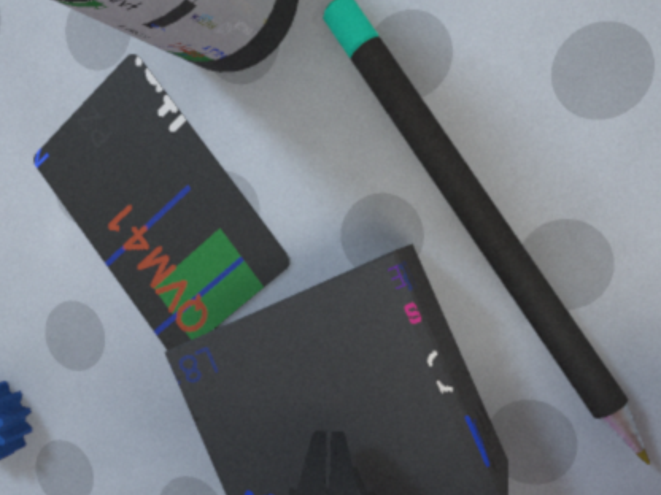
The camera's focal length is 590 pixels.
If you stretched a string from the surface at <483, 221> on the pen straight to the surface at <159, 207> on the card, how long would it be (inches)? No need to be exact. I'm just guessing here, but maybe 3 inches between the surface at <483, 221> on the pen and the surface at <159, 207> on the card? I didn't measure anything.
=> 4
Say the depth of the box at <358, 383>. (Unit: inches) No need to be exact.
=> 6
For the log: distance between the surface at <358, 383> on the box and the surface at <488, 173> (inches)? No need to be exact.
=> 3
